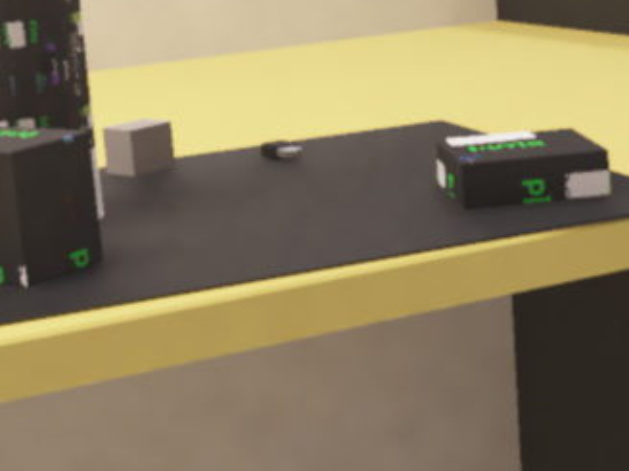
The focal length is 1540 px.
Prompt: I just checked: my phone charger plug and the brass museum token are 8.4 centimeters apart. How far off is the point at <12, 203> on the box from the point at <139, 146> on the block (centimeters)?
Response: 26.2 centimeters

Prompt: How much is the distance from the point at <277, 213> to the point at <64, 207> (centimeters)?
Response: 14 centimeters

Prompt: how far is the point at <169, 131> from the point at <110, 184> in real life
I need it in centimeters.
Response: 6.2 centimeters

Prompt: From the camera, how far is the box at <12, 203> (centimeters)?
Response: 72.4 centimeters

